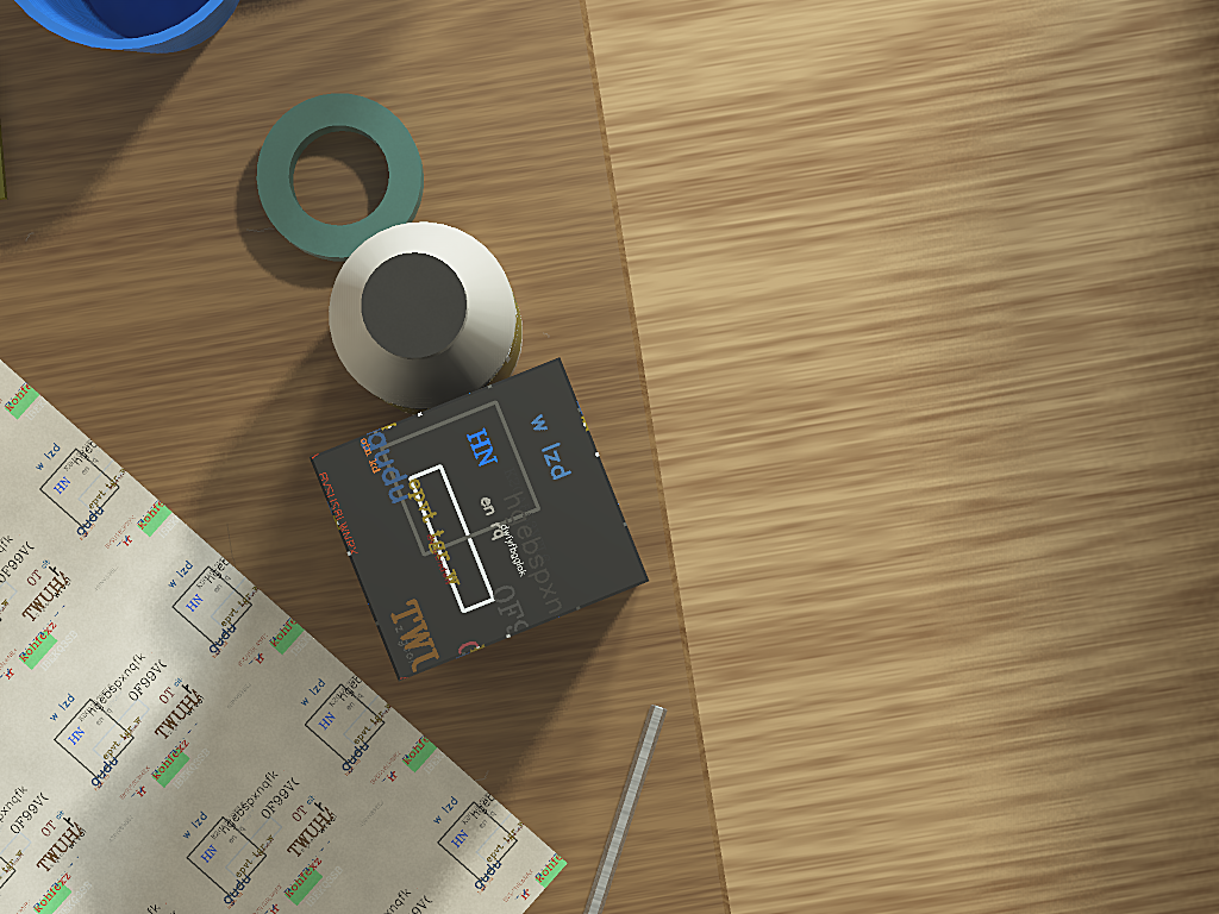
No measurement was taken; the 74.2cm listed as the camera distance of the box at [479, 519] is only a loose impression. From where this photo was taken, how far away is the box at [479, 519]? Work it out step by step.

Physical size ≈ 7.4 cm
Edge pixels: (353, 569), (603, 469)
Size in pixels = √((603 - 353)² + (569 - 469)²) = 269 px
Focal length ≈ 4240 px
Distance = focal length · physical size / size in pixels = 4240 · 7.4 / 269 = 116.6 cm
